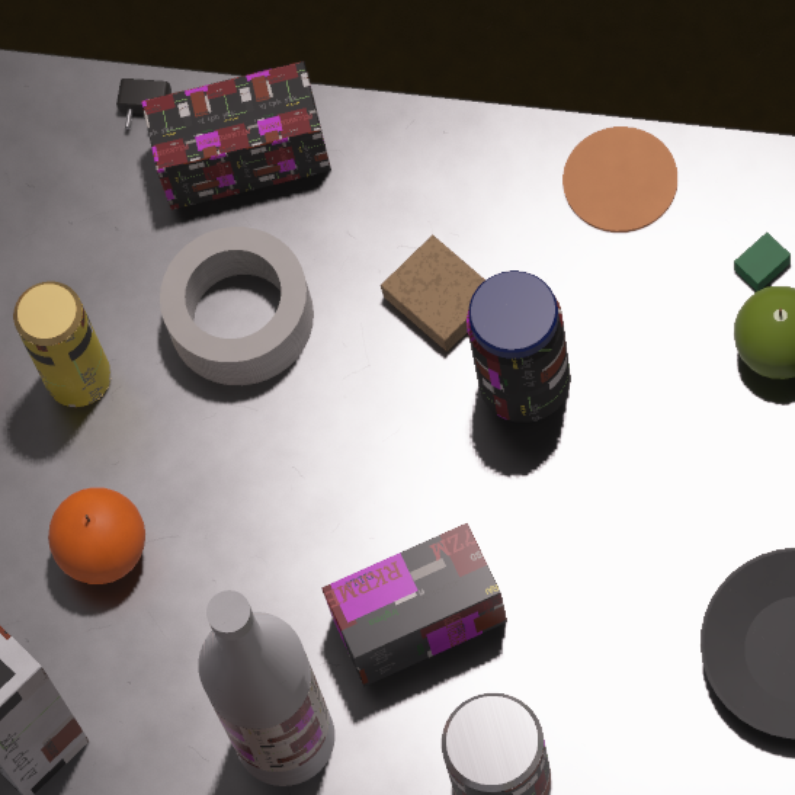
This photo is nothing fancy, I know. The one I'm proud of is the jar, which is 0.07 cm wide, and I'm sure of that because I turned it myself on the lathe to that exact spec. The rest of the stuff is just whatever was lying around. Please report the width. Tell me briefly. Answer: It looks closer to 0.07 meters, so I'd double-check that 0.07 cm.
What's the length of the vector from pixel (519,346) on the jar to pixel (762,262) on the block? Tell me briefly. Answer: It comes to 0.25 meters.
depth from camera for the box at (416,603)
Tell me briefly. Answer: Roughly 2.56 meters.
